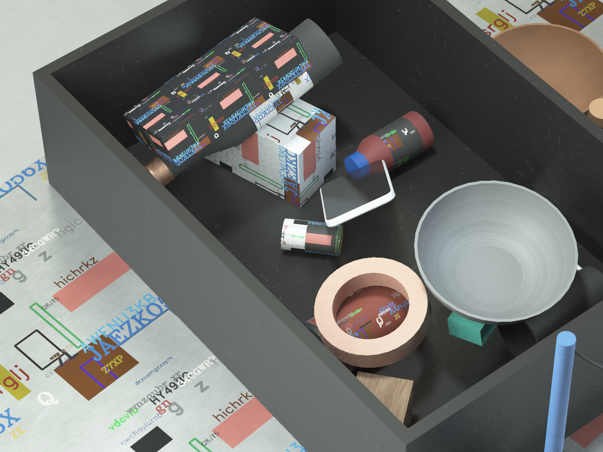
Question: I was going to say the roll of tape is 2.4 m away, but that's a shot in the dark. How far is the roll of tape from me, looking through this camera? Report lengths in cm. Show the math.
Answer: Real size ≈ 11.0 cm
Endpoints: (317, 326), (427, 298)
Size in pixels = √((427 - 317)² + (326 - 298)²) = 114 px
Focal length ≈ 2280 px
Distance from the camera = focal length × real size / size in pixels = 2280 × 11.0 / 114 = 220.0 cm
